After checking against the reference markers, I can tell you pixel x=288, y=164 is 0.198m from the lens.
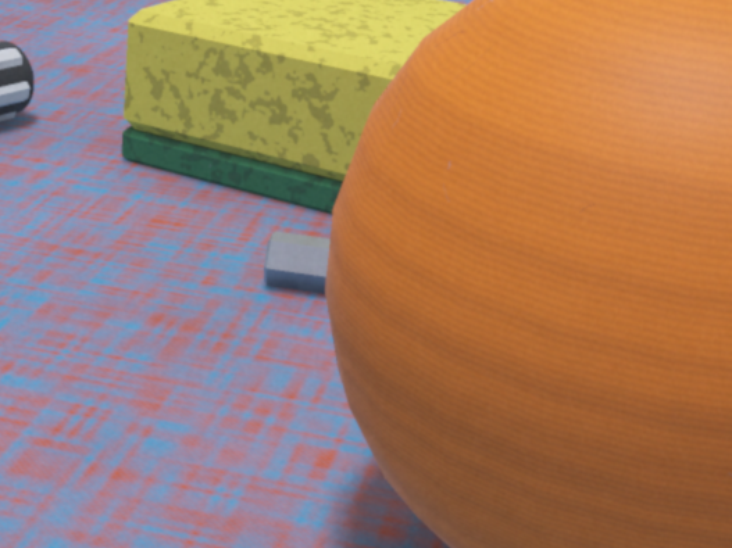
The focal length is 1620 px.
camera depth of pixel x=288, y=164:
0.198m
